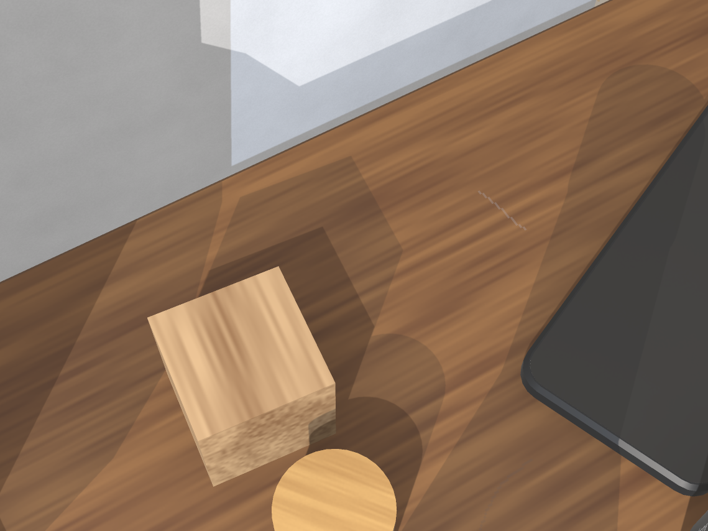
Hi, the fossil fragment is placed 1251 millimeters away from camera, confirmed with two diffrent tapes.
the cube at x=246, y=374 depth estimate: 298 millimeters
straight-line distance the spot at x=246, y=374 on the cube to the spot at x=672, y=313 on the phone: 140 millimeters
